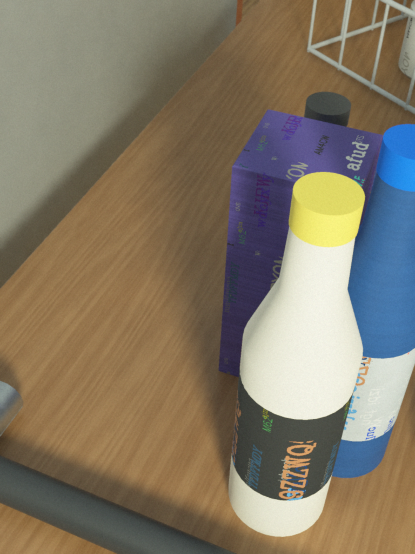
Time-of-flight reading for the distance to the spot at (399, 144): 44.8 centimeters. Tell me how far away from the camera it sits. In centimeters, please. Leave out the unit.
44.8
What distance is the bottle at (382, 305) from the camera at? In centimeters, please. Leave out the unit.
49.7
